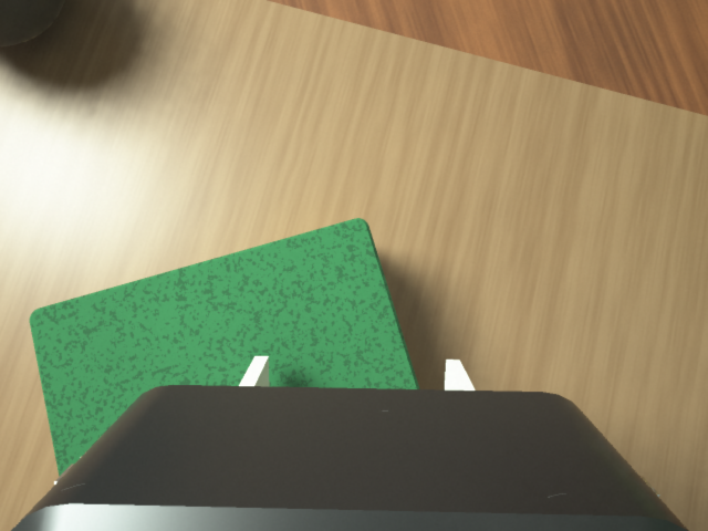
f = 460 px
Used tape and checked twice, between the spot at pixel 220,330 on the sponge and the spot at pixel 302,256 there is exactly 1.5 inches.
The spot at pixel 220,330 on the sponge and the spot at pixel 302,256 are 1.5 inches apart.
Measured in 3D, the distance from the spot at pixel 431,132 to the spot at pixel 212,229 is 4.4 inches.
